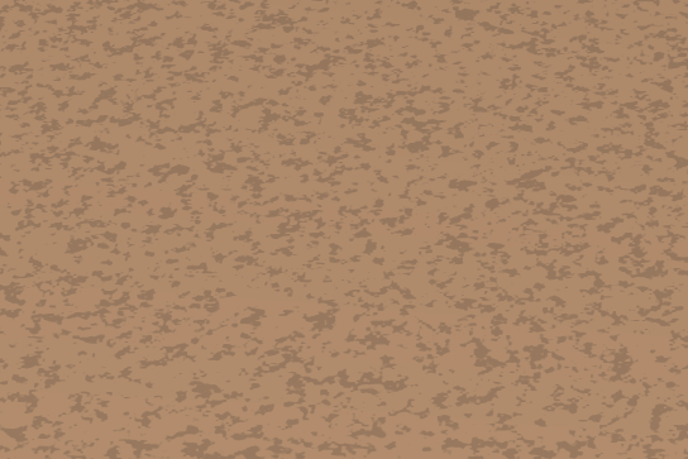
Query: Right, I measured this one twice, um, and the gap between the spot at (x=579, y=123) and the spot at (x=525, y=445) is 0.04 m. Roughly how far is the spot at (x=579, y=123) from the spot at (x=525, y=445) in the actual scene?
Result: I'll go with the given 0.04 m.
